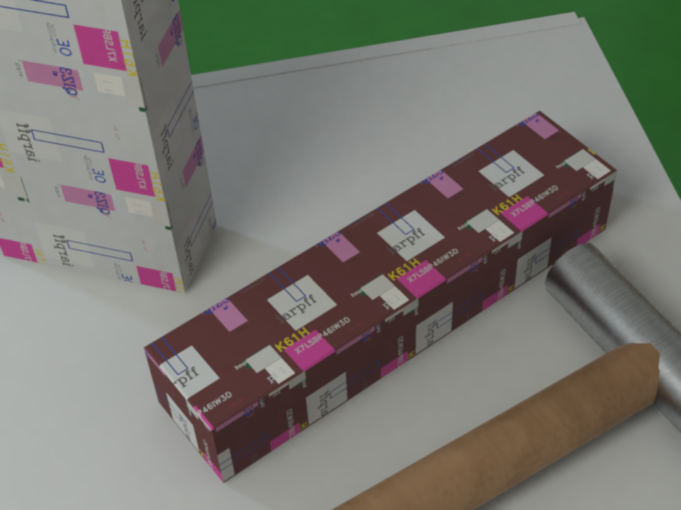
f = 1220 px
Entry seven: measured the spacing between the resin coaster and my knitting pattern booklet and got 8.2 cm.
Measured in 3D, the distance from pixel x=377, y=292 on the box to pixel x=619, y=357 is 9.4 cm.
